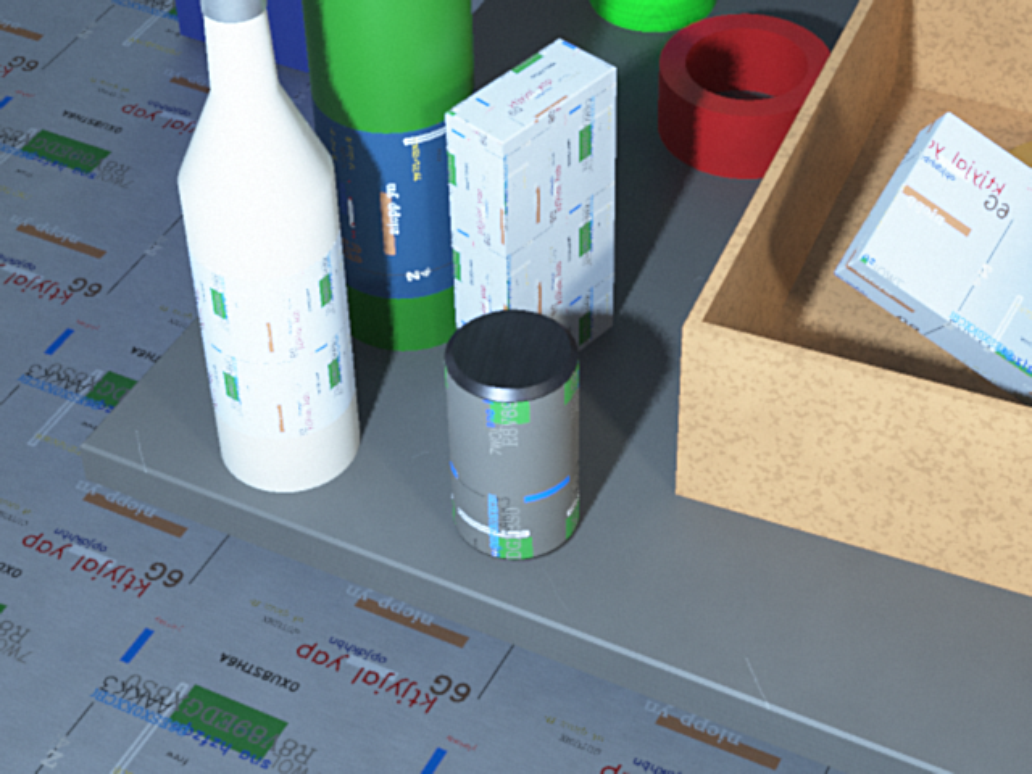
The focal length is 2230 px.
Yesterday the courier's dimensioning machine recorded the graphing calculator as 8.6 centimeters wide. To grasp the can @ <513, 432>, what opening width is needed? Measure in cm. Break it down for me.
Distance from the camera ≈ 110.9 cm
Edge pixels: (449, 434), (578, 434)
Apparent span = 578 - 449 = 129 px
Real span = distance from the camera * apparent span / focal length = 110.9 * 129 / 2230 = 6.4 cm
